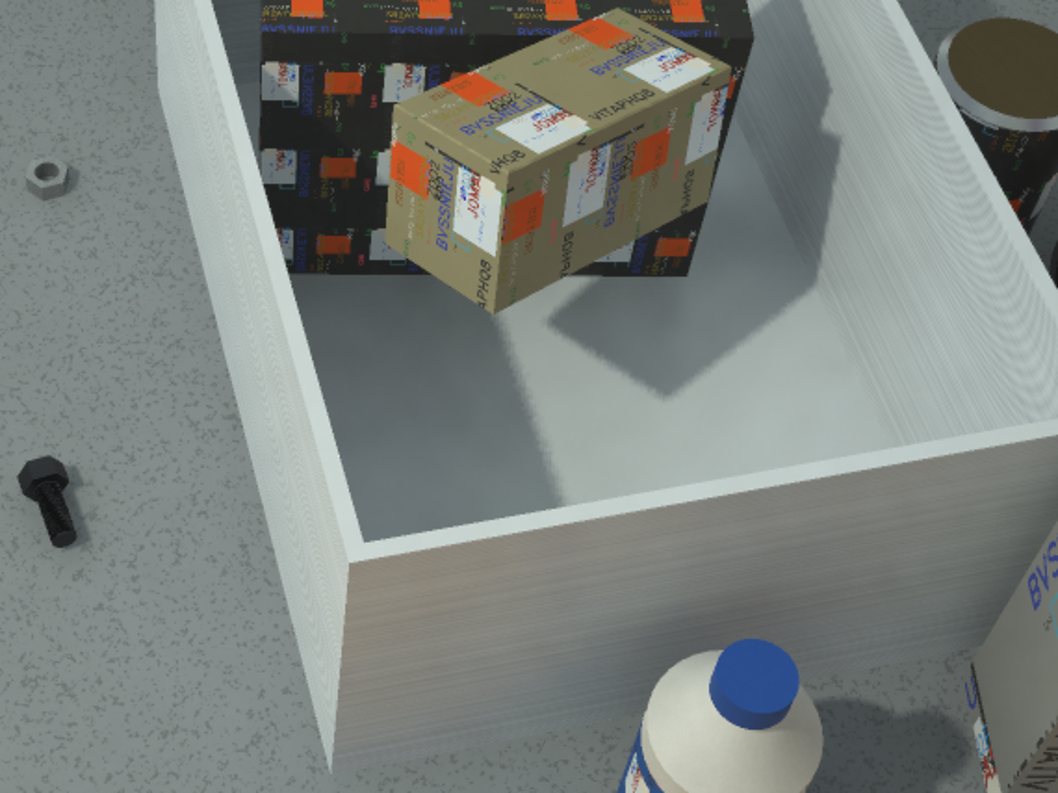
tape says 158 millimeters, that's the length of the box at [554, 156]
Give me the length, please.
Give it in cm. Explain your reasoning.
True span ≈ 15.8 cm (as stated)
So the length is 15.8 cm.
